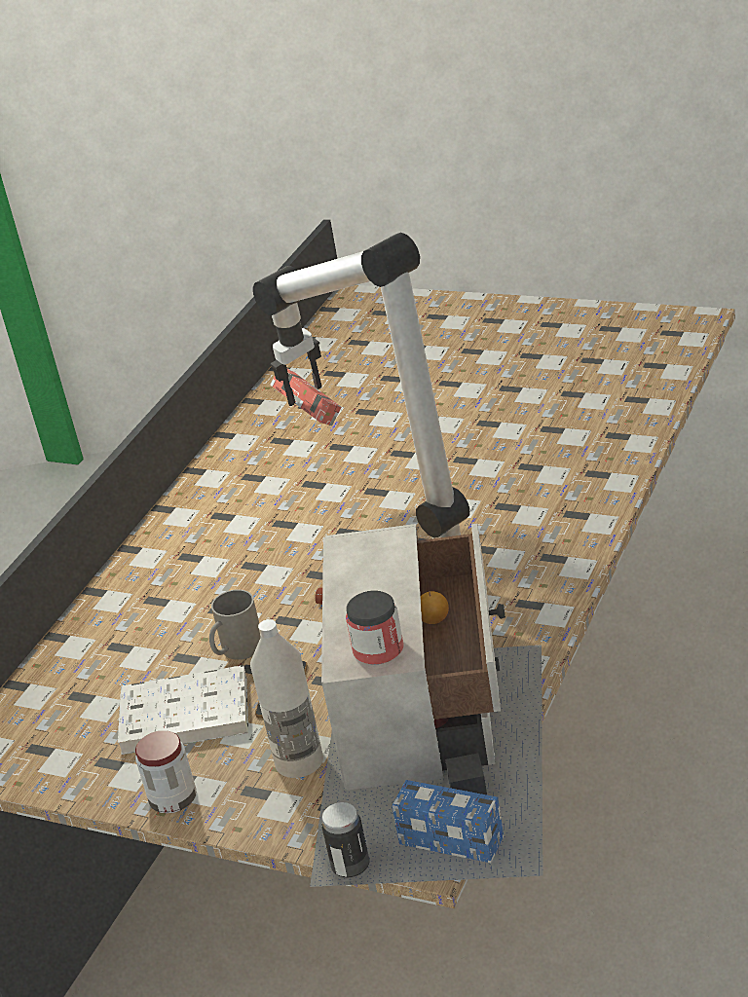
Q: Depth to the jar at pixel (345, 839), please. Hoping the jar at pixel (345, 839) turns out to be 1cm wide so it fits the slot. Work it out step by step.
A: Actual span: about 6.3 cm
Opposite edges: (325, 844), (363, 835)
Span in pixels = sqrt((363 - 325)^2 + (844 - 835)^2) = 39 px
Focal length: about 1730 px
Depth = focal length * actual span / span in pixels = 1730 * 6.3 / 39 = 279.5 cm
